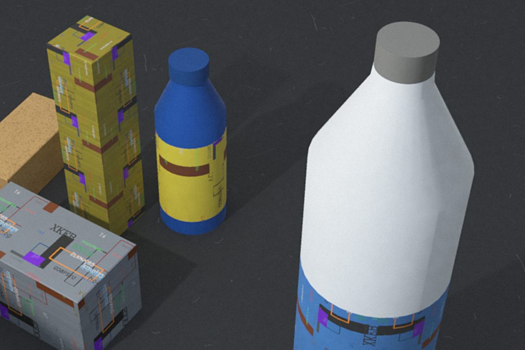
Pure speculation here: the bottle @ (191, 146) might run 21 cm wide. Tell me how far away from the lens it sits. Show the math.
Real span ≈ 5.4 cm
Edges: (155, 141), (225, 141)
Span in pixels = 225 - 155 = 70 px
Focal length ≈ 1000 px
Depth = focal length × real span / span in pixels = 1000 × 5.4 / 70 = 77.1 cm
